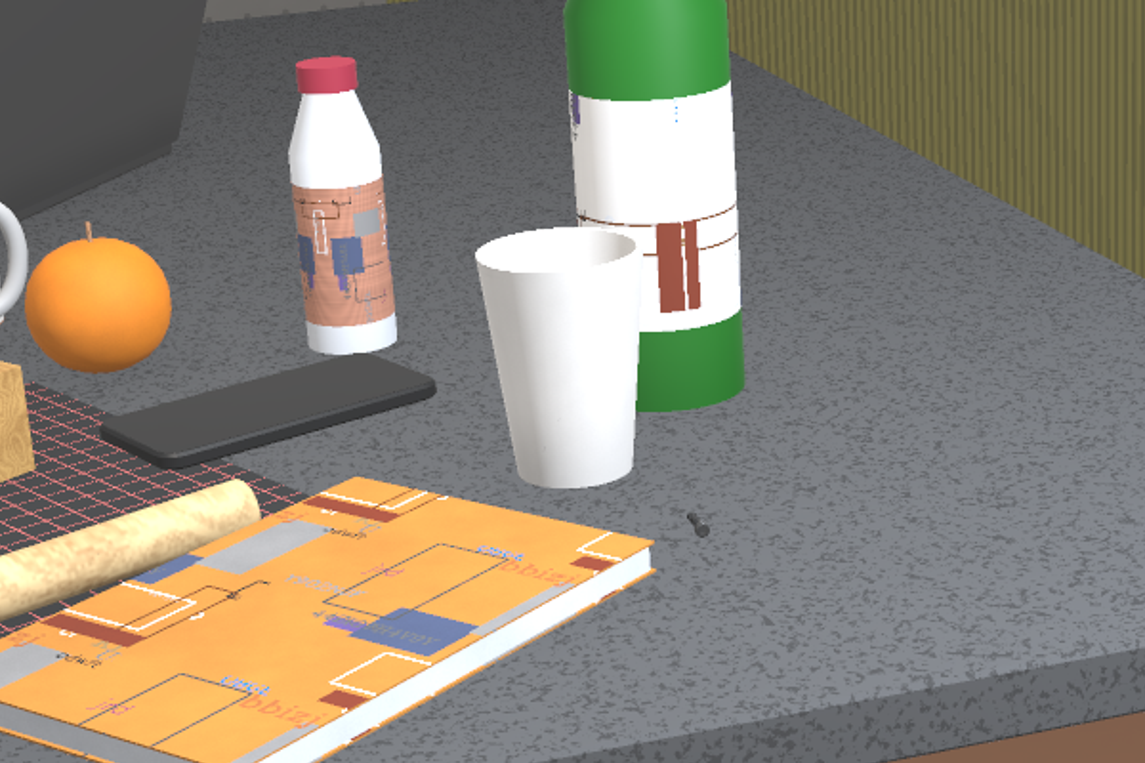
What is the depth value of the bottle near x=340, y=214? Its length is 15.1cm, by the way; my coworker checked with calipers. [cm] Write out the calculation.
Actual span ≈ 15.1 cm (from the question)
Endpoints: (324, 57), (354, 351)
Apparent span = √((354 − 324)² + (351 − 57)²) = 296 px
Focal length ≈ 2740 px
Distance = focal length × actual span / apparent span = 2740 × 15.1 / 296 = 139.8 cm
